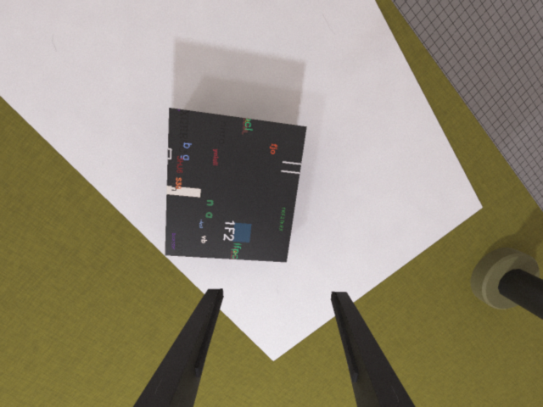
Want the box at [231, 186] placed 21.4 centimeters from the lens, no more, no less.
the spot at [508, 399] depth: 45.6 centimeters
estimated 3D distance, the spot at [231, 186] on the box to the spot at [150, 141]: 11 centimeters
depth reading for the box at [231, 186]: 25.2 centimeters
